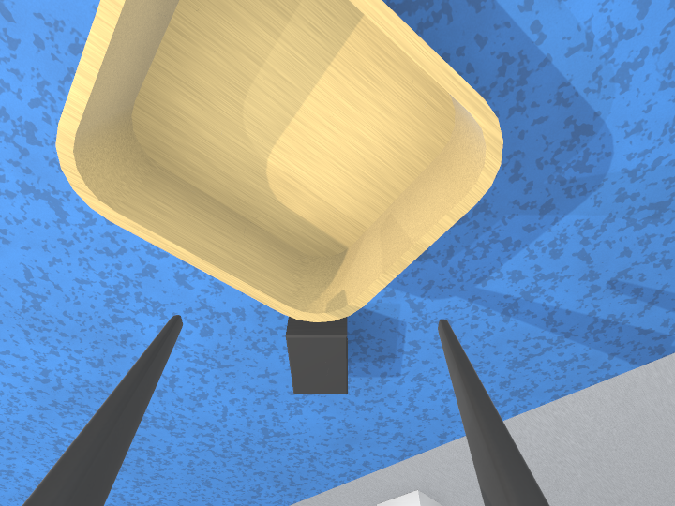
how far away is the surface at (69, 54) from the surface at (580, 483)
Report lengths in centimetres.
253.4
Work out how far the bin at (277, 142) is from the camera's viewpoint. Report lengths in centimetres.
19.5
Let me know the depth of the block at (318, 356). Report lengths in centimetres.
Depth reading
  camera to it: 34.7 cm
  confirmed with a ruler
34.7
